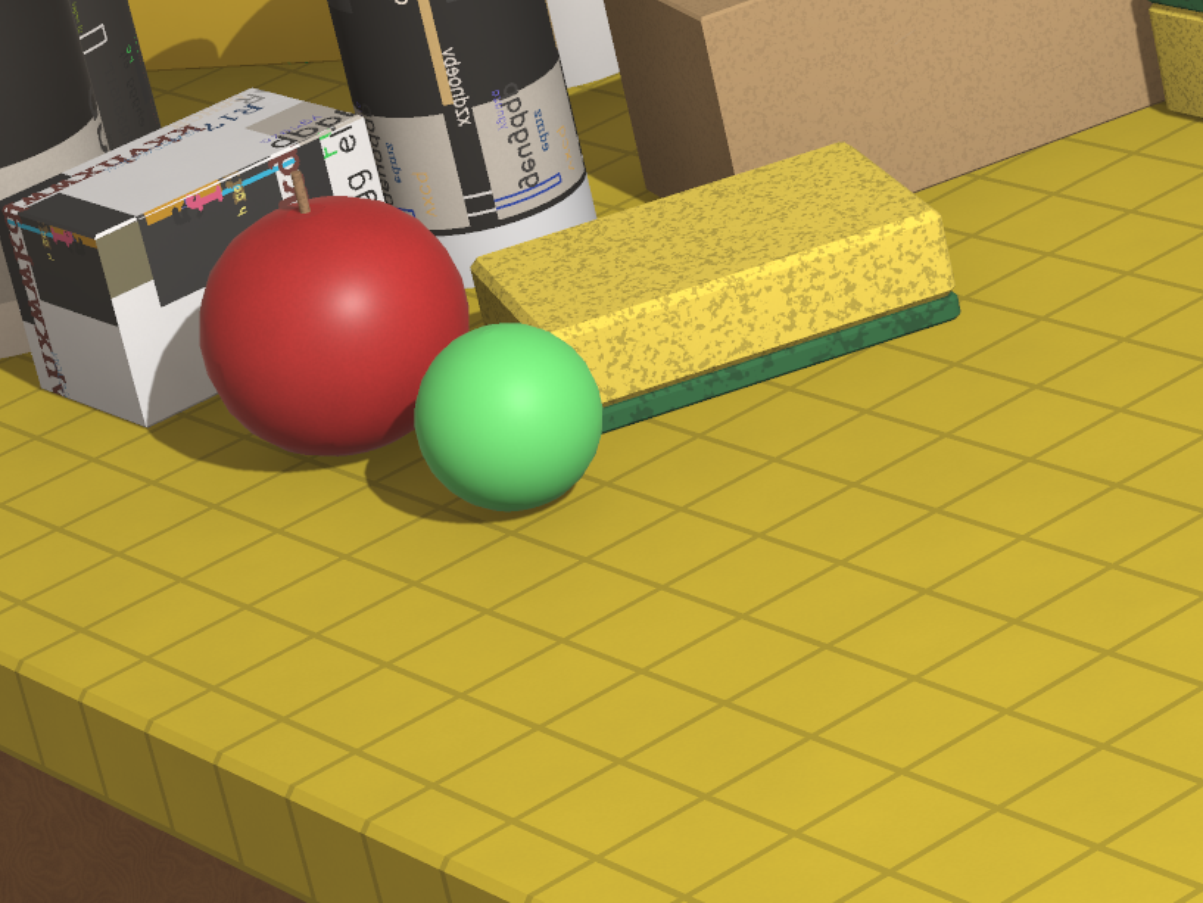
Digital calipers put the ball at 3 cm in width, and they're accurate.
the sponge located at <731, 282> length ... 7 cm
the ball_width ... 3 cm
